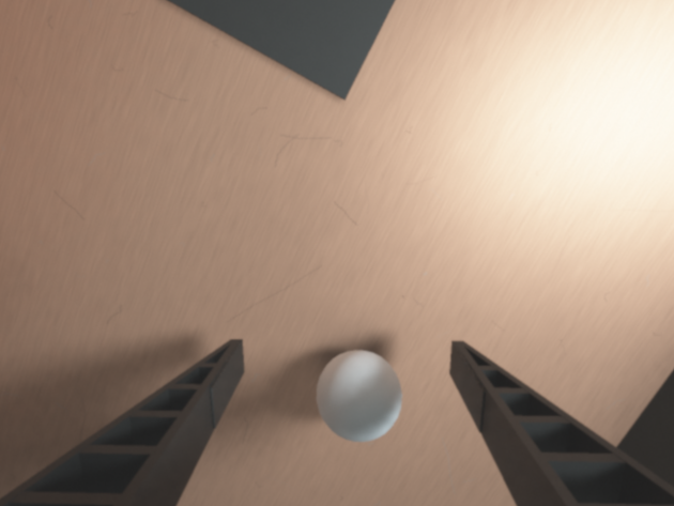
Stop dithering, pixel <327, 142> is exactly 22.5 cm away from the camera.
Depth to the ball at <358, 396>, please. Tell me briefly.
Depth: 20.3 cm.

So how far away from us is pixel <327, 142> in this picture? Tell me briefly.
I'll go with the given 22.5 cm.

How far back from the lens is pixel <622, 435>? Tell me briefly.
The camera is 26.1 cm from pixel <622, 435>.

